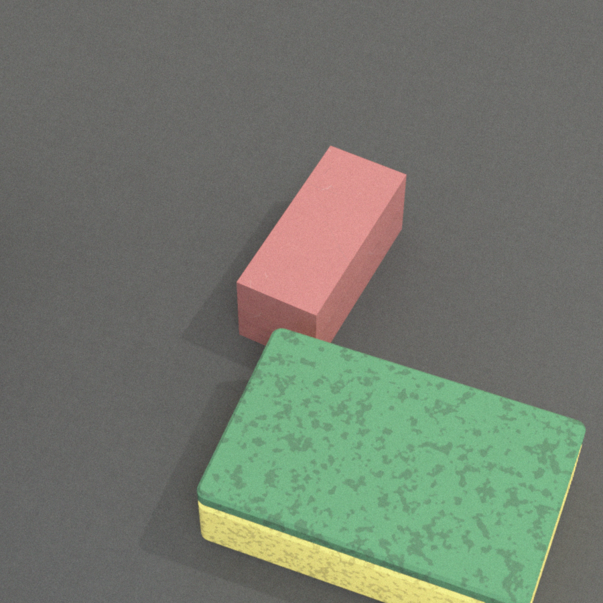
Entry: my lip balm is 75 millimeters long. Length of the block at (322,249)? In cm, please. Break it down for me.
Depth ≈ 51.9 cm
Edges: (263, 344), (376, 163)
Size in the image = √((376 - 263)² + (344 - 163)²) = 213 px
Focal length ≈ 1560 px
Real size = depth × size in the image / focal length = 51.9 × 213 / 1560 = 7.1 cm
